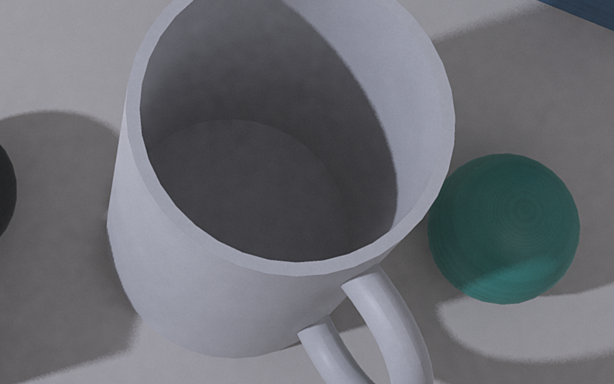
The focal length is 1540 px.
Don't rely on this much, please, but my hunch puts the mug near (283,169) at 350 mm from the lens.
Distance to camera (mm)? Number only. 450
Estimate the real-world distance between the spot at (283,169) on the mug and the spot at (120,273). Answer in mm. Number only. 59
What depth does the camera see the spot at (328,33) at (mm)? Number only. 376
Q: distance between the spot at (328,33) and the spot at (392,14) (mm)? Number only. 32
